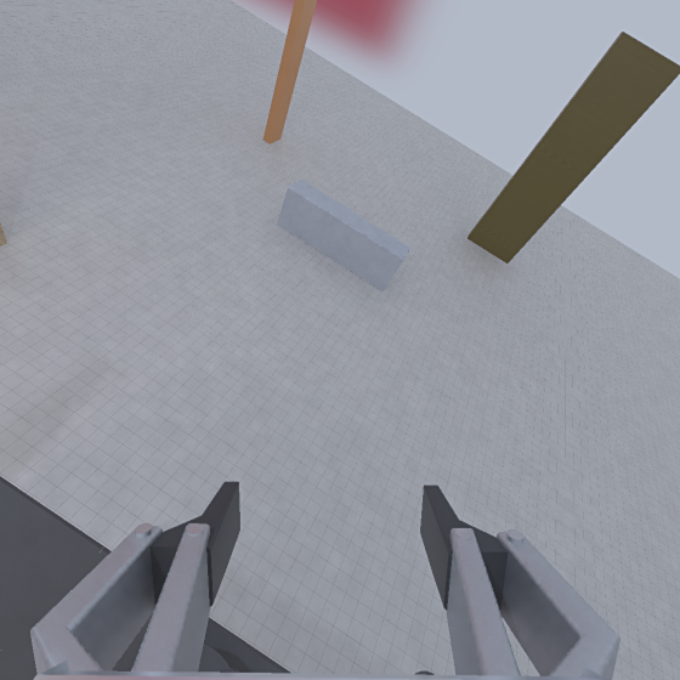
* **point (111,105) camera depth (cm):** 207
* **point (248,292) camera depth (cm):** 161.7
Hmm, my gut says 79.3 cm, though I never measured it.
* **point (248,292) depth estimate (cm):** 161.7
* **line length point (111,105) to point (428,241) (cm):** 190.4
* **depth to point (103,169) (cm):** 174.7
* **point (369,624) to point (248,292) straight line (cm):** 120.8
